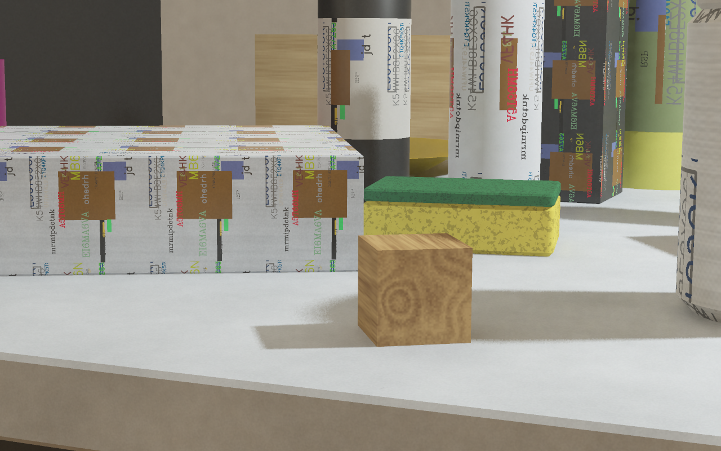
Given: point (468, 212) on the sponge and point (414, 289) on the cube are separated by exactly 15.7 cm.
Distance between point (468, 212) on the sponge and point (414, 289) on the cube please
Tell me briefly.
Going straight from point (468, 212) on the sponge to point (414, 289) on the cube covers 15.7 cm.

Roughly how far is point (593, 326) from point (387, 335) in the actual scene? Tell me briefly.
The vector from point (593, 326) to point (387, 335) has a length of 6.9 cm.

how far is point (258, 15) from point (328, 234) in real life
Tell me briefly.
Measured in 3D, the distance from point (328, 234) to point (258, 15) is 304.6 cm.

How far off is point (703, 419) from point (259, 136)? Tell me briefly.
Measured point to point, point (259, 136) and point (703, 419) are 30.2 cm apart.

